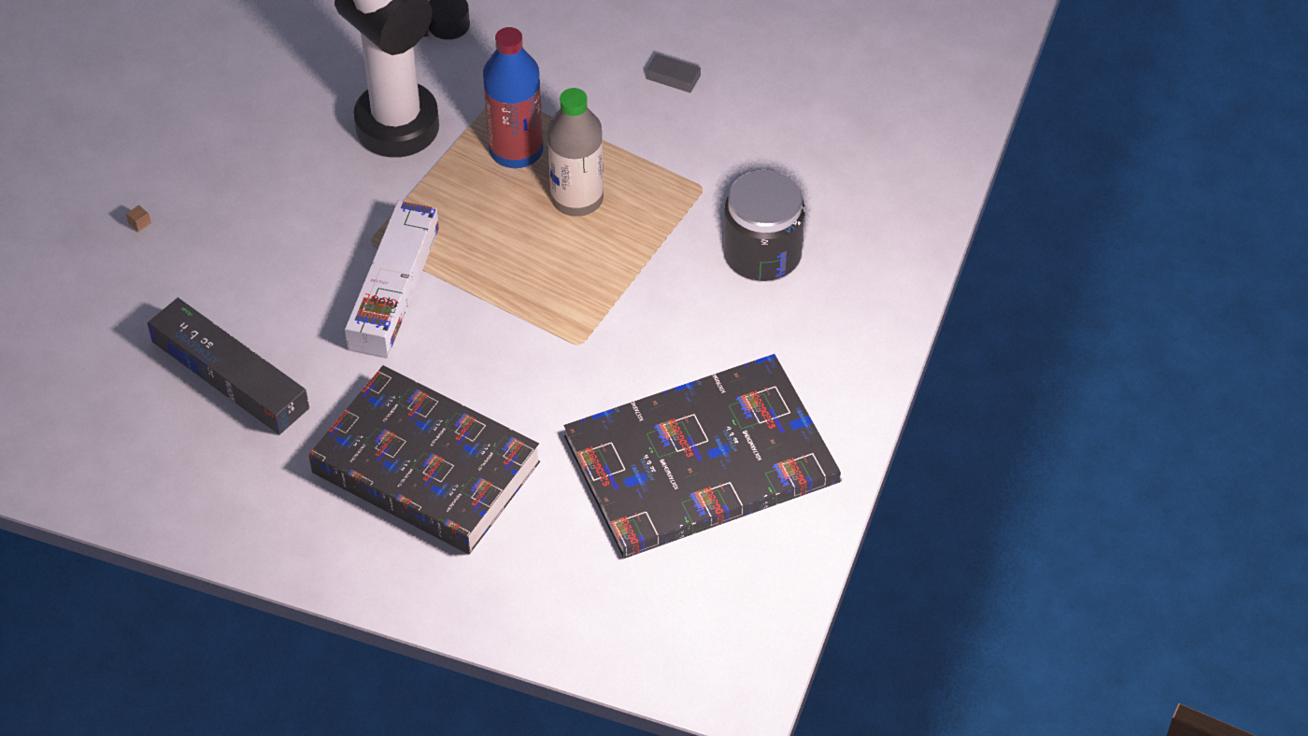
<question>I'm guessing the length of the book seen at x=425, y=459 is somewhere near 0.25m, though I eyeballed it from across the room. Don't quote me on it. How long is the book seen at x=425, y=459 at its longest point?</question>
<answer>Roughly 0.2m.</answer>
